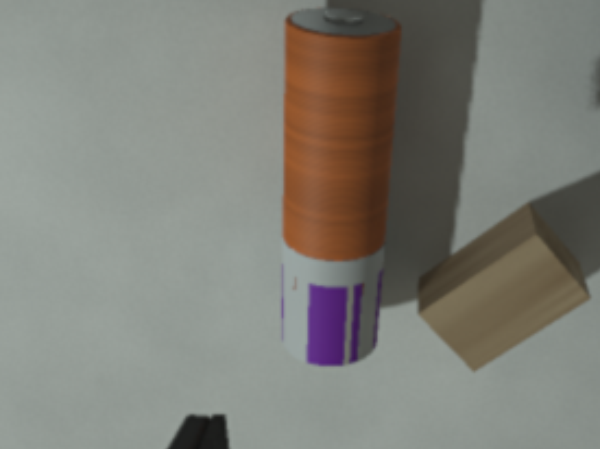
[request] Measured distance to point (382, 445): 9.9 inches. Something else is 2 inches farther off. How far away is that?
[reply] 11.9 inches
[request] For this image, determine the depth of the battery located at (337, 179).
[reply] about 7.3 inches
